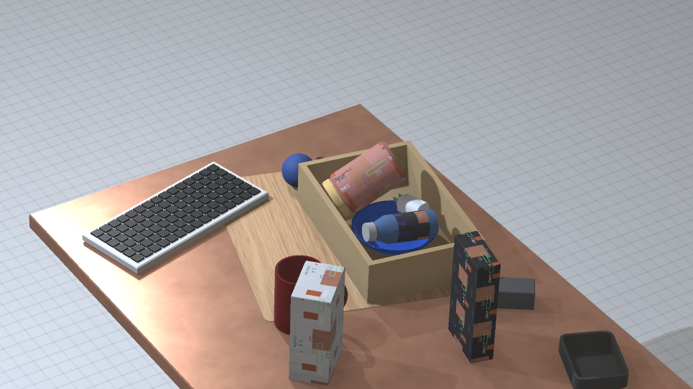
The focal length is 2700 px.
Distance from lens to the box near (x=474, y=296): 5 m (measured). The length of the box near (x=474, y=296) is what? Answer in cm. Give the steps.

Distance from the camera ≈ 500.0 cm (from the question)
Edges: (469, 362), (478, 233)
Size in the image = √((478 - 469)² + (362 - 233)²) = 129 px
Real size = distance from the camera × size in the image / focal length = 500.0 × 129 / 2700 = 23.9 cm
